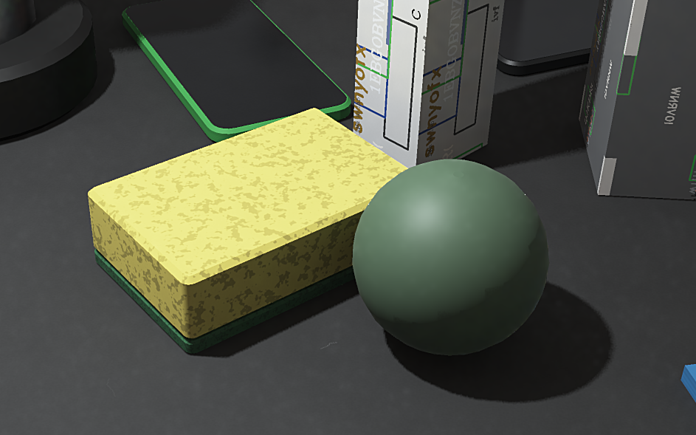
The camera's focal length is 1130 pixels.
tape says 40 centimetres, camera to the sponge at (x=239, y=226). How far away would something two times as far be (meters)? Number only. 0.8
